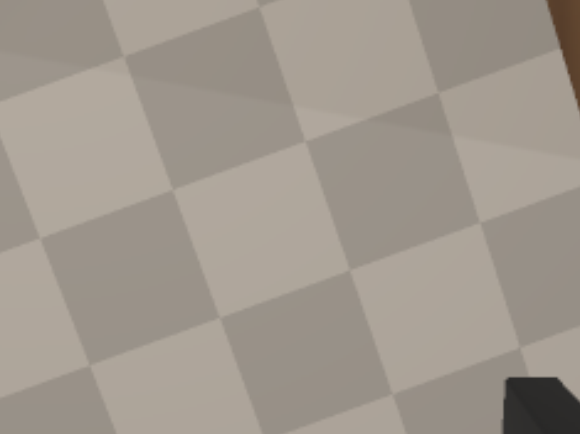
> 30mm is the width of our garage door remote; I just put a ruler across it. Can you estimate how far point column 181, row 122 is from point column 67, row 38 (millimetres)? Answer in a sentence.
It's about 40mm.
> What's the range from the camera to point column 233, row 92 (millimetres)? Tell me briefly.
Estimated at 284mm.
